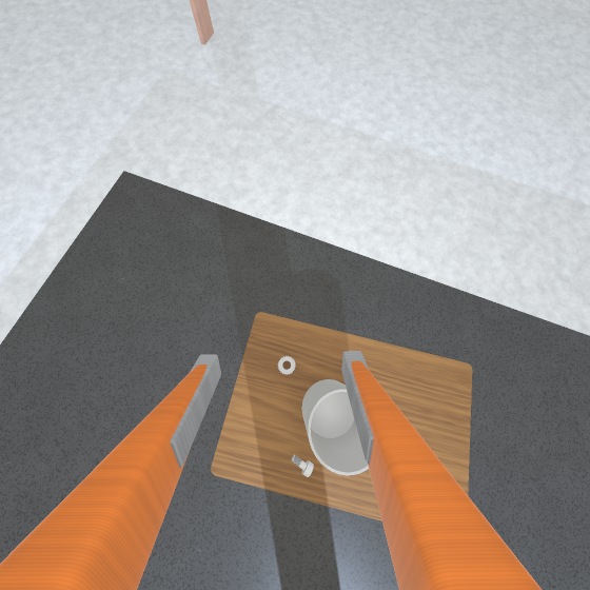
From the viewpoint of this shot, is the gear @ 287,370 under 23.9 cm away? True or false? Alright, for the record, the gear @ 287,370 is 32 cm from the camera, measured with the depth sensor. False
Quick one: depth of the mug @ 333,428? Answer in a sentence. That's 31 cm.
